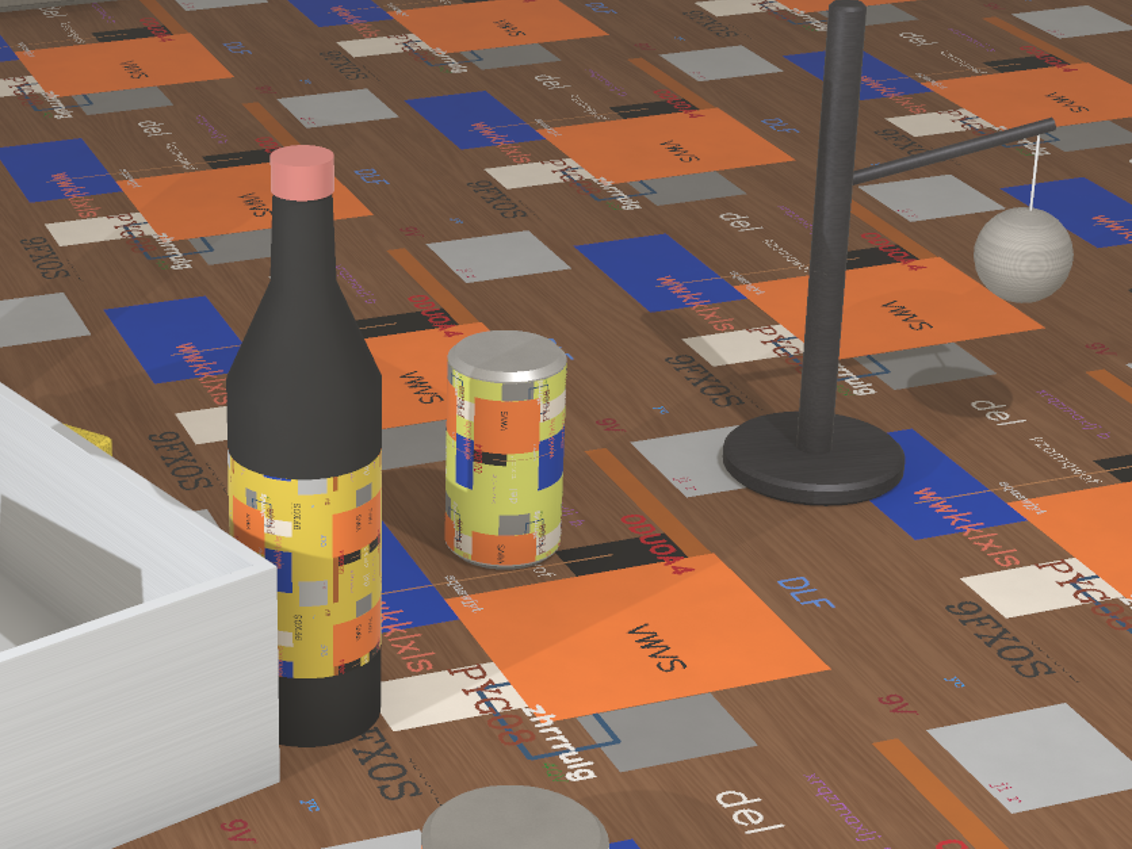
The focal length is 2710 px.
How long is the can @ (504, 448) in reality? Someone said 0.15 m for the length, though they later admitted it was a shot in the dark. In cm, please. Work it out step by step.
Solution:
Distance ≈ 151.9 cm
Opposite edges: (503, 569), (507, 331)
Apparent size = √((507 - 503)² + (569 - 331)²) = 238 px
Actual size = distance × apparent size / focal length = 151.9 × 238 / 2710 = 13.3 cm
